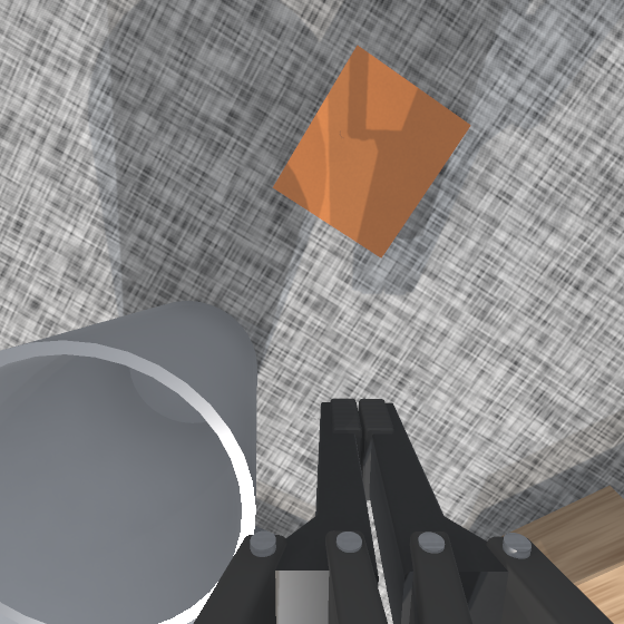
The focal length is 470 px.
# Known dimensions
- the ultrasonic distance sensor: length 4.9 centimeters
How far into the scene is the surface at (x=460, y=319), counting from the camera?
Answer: ~18.4 centimeters
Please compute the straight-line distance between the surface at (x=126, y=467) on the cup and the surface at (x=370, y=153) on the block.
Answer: ~13 centimeters
